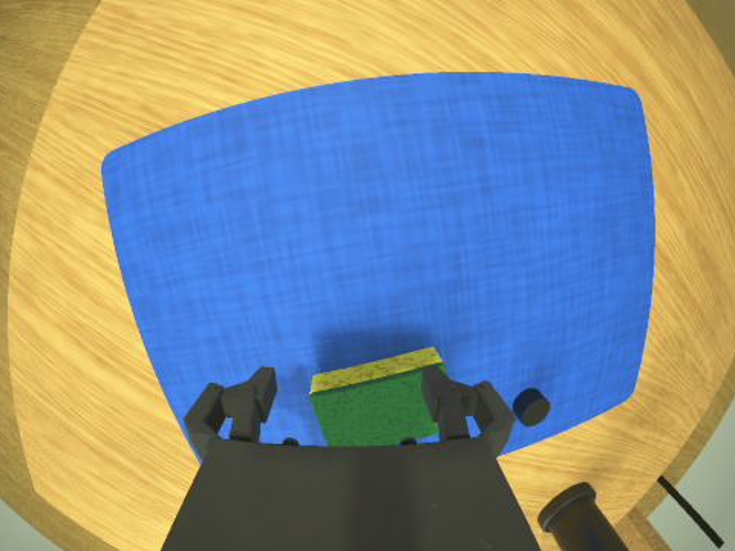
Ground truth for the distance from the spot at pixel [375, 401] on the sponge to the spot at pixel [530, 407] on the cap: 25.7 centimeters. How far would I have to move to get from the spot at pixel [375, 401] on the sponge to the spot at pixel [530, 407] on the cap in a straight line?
The answer is 25.7 centimeters.
